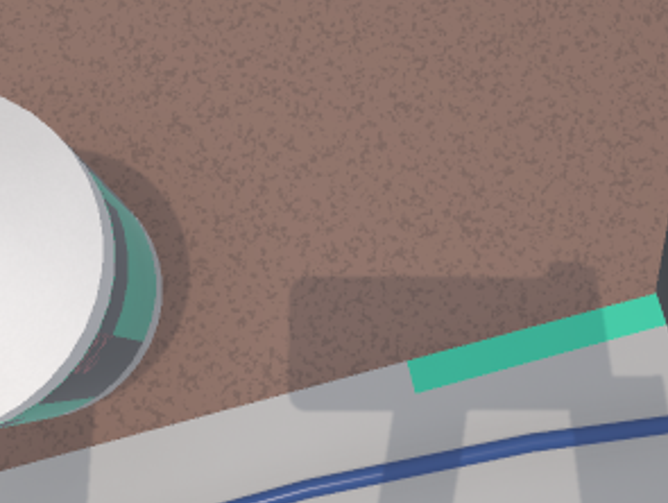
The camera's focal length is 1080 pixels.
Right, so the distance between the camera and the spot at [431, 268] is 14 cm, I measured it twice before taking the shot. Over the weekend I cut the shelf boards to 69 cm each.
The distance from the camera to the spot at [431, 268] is 14 cm.
